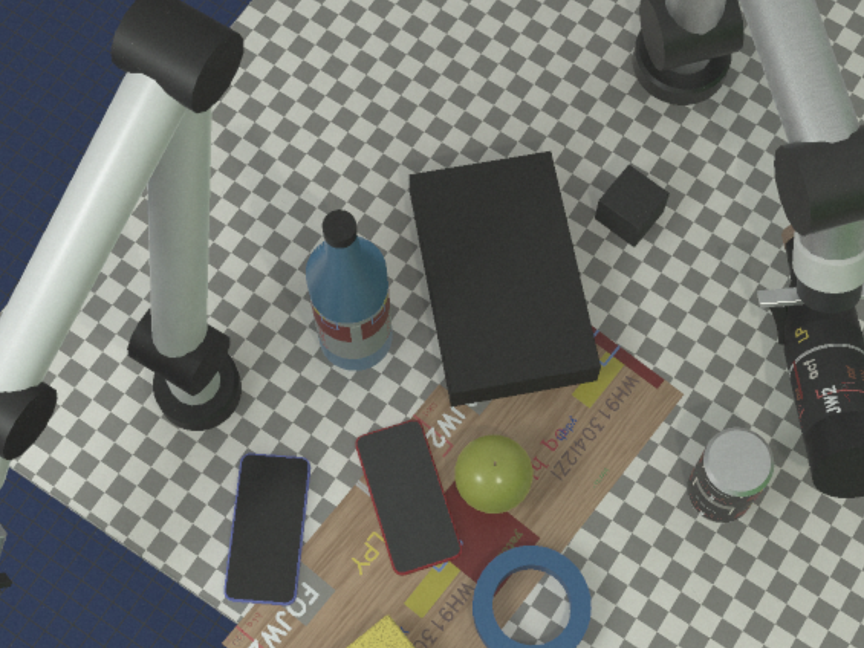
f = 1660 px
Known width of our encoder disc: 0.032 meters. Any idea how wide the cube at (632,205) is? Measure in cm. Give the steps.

Depth ≈ 172.4 cm
Edges: (609, 189), (654, 222)
Size in the image = sqrt((654 - 609)^2 + (222 - 189)^2) = 56 px
True size = depth * size in the image / focal length = 172.4 * 56 / 1660 = 5.8 cm
